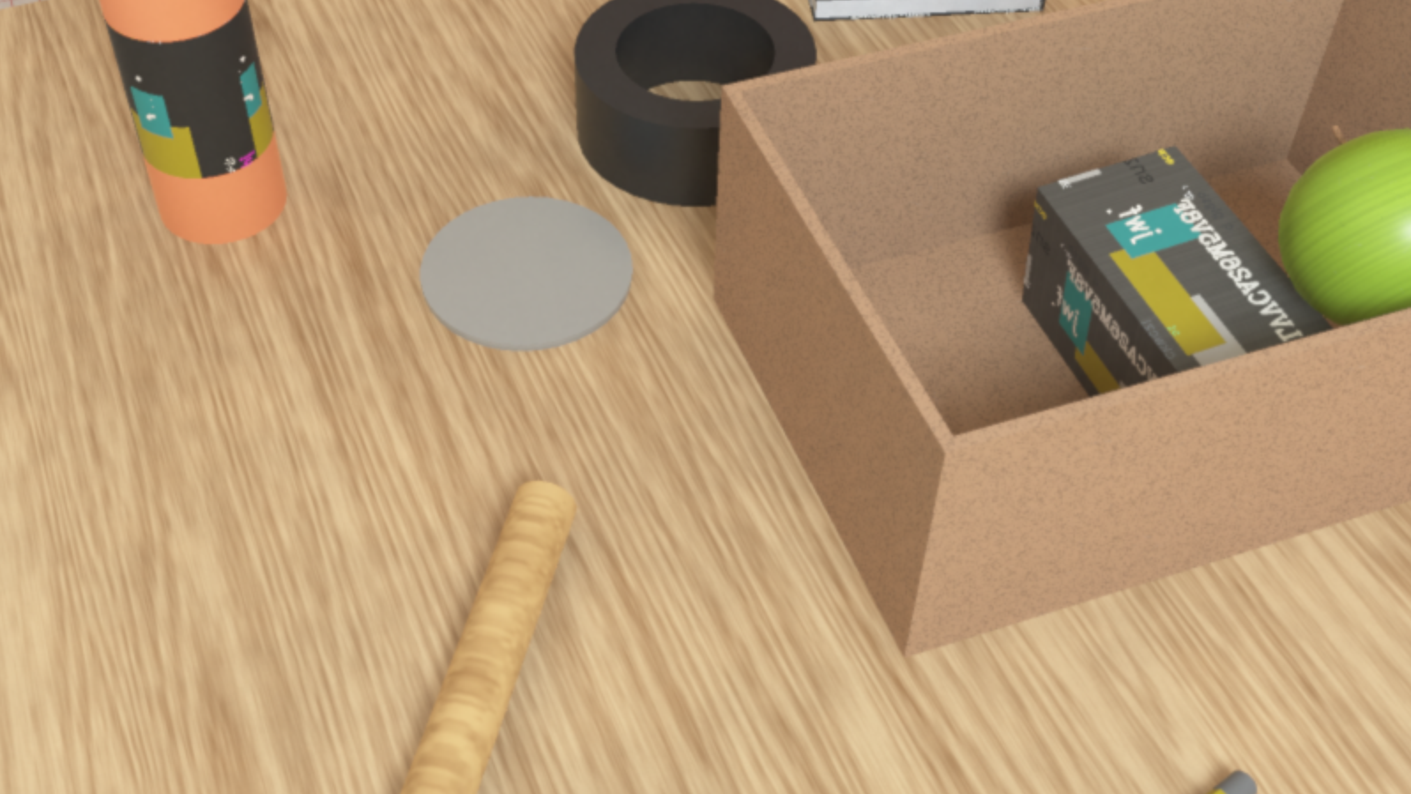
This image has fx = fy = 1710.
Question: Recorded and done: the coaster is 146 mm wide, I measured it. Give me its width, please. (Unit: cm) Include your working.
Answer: Physical size = 14.6 cm (from the question)
No estimate is needed, so the answer is 14.6 cm.
